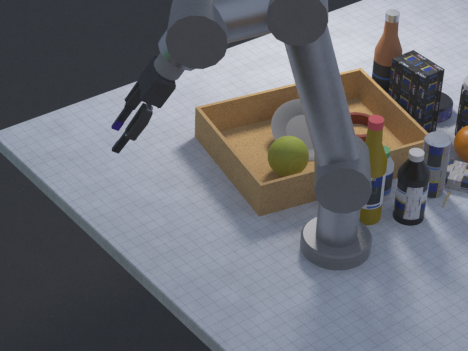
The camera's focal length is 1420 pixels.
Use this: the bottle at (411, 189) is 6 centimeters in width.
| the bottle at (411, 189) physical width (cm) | 6 |
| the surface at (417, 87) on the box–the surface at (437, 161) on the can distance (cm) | 22 |
